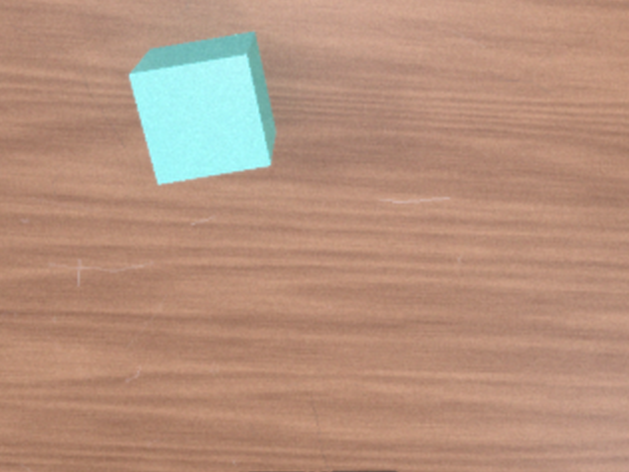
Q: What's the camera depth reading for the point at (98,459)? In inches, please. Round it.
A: Around 11in.
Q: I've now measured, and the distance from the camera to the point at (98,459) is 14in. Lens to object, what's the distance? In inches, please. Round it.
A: The camera is 14in from the point at (98,459).
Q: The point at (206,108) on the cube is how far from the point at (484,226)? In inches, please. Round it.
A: 4in
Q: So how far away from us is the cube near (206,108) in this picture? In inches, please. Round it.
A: The depth is 11in.
